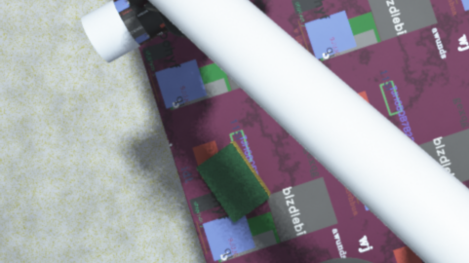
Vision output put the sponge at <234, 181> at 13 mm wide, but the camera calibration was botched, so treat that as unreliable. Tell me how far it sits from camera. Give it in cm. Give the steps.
Physical size ≈ 6.5 cm
Edge pixels: (214, 195), (253, 168)
Size in pixels = √((253 − 214)² + (195 − 168)²) = 47 px
Focal length ≈ 680 px
Depth = focal length × physical size ÷ size in pixels = 680 × 6.5 ÷ 47 = 94.0 cm
